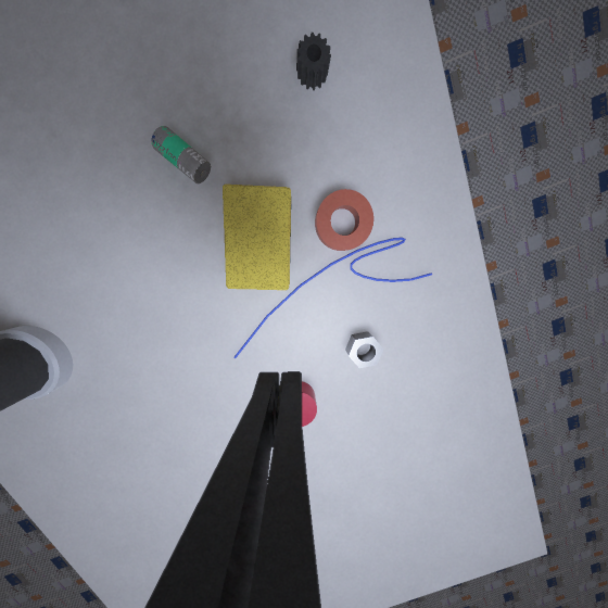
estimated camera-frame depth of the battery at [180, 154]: 8.7 inches
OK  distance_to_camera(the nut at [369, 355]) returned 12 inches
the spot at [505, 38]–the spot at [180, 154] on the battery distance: 65.6 inches
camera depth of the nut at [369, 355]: 12 inches
